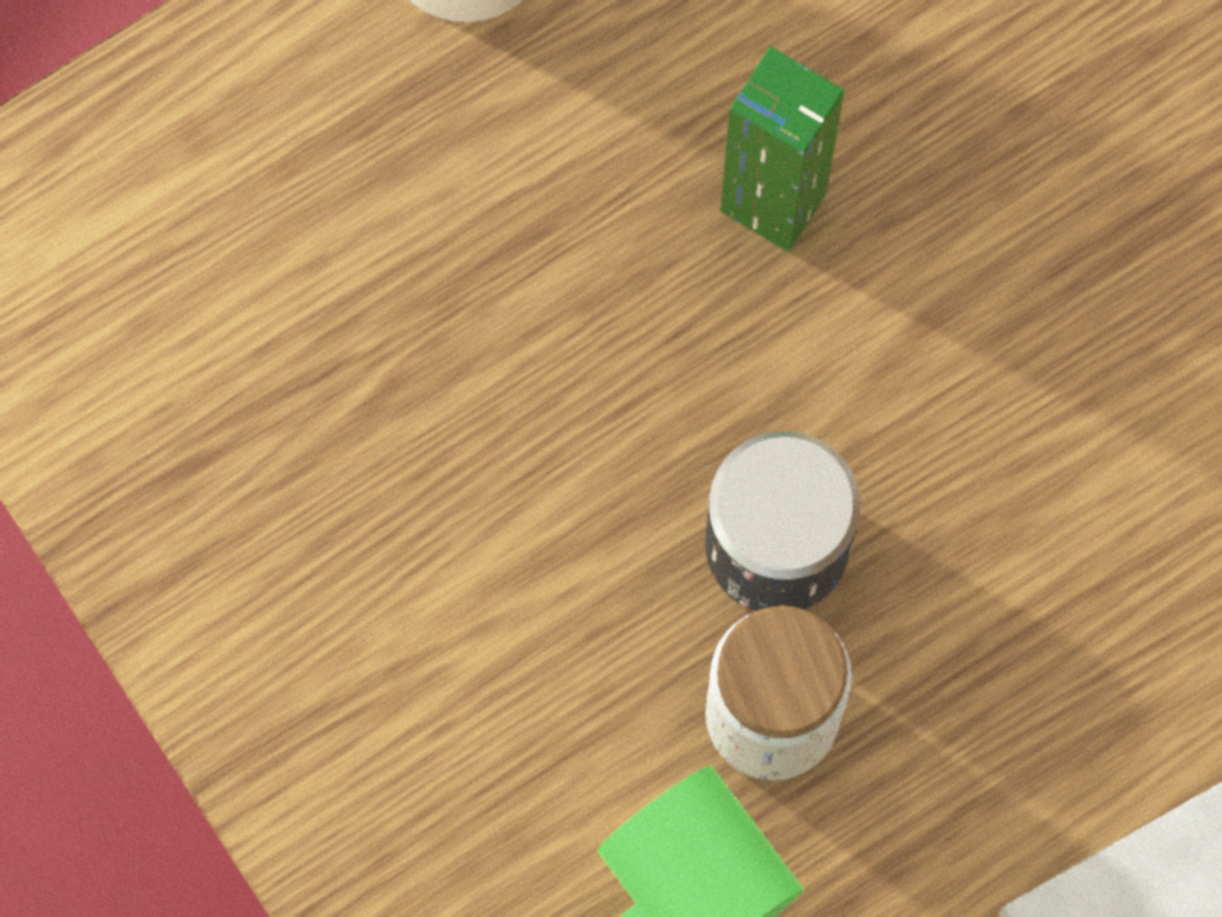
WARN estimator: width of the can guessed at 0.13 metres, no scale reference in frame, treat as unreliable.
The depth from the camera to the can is 2.28 metres.
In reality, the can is 0.07 metres wide.
